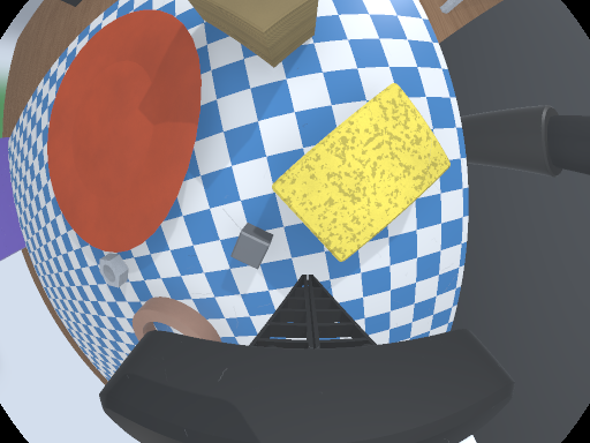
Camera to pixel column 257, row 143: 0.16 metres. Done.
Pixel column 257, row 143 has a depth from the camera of 0.16 metres.
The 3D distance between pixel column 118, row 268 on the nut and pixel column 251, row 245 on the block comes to 0.175 metres.
